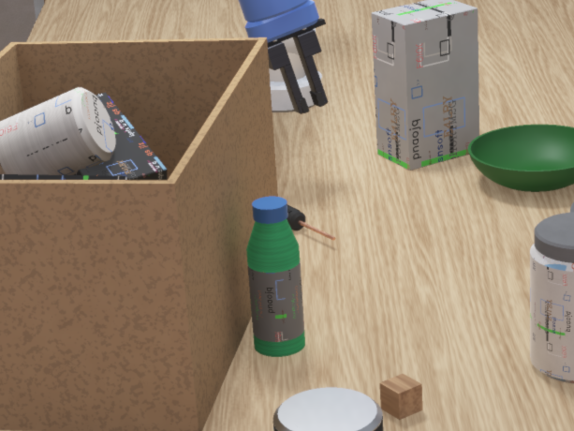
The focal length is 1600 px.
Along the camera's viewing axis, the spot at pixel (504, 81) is 2.08 m out.
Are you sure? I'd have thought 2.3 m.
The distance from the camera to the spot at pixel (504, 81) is 2.08 m.
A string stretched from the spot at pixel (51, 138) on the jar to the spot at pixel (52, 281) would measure 0.2 m.
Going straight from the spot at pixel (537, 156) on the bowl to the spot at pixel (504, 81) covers 0.3 m.
